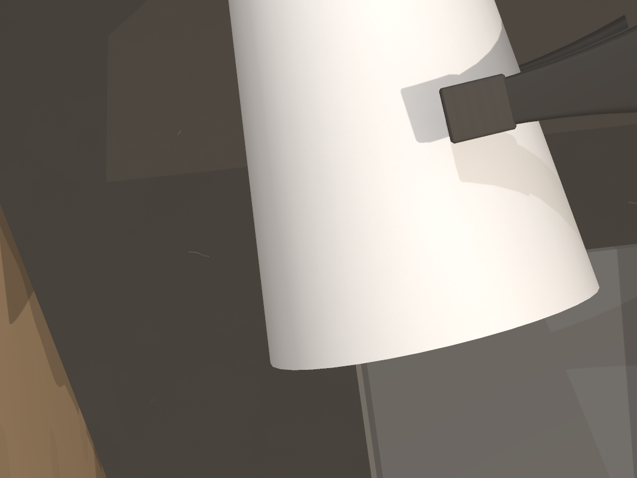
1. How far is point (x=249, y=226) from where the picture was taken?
Approximately 1415 millimetres
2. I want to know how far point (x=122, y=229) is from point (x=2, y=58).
Approximately 185 millimetres
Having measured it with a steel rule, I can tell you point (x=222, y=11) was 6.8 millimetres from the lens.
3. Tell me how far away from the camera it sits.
About 1489 millimetres, going by the photo. Is 6.8 millimetres a typo?
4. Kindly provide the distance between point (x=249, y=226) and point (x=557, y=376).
Approximately 792 millimetres
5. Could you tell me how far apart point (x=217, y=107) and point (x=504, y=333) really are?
Approximately 837 millimetres
